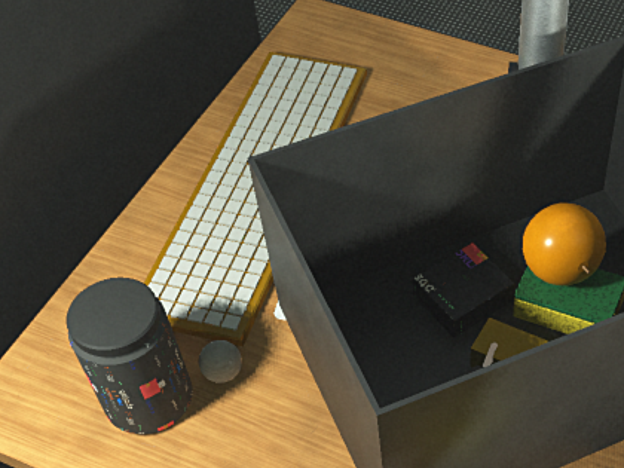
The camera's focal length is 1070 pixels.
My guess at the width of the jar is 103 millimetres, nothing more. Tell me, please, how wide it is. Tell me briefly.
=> 86 millimetres, roughly.
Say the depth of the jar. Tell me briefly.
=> The jar sits about 947 millimetres away.
